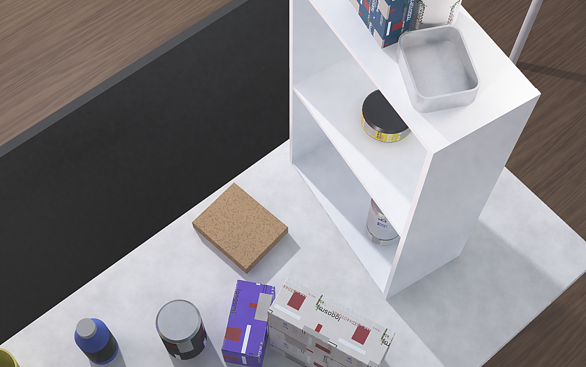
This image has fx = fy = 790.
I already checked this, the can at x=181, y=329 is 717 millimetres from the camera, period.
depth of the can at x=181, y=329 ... 717 millimetres
